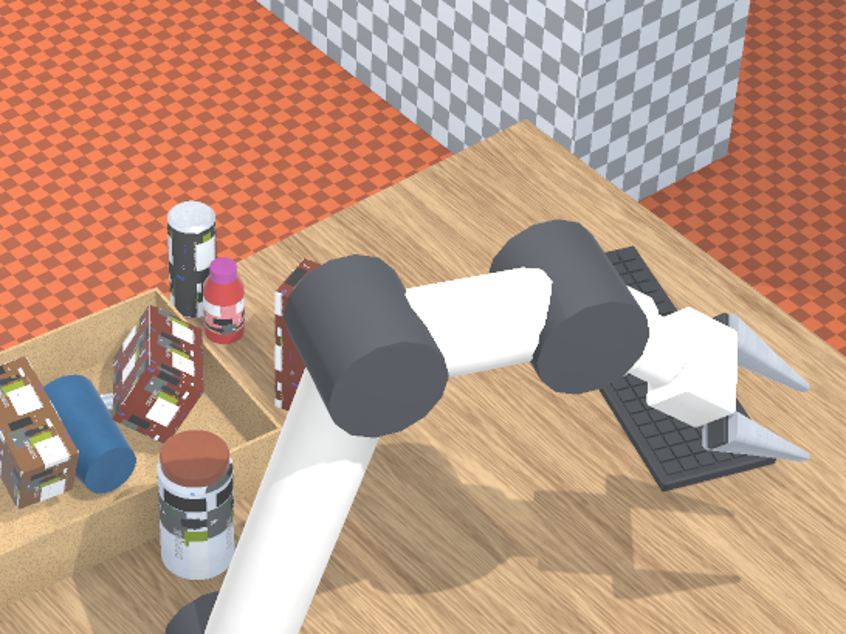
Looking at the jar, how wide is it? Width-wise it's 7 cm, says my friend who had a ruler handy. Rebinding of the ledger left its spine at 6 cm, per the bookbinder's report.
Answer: 7 cm
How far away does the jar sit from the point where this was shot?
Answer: approximately 245 cm
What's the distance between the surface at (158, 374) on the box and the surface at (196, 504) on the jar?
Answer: approximately 18 cm
